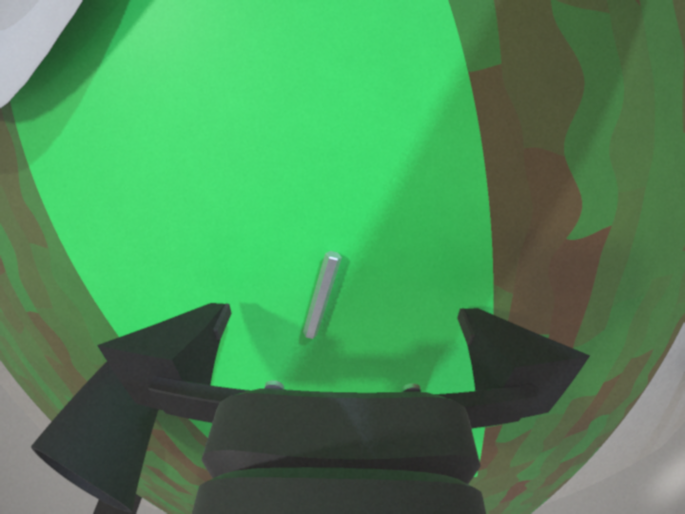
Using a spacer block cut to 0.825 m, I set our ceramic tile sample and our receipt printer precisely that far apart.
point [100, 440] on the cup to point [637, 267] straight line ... 0.311 m.
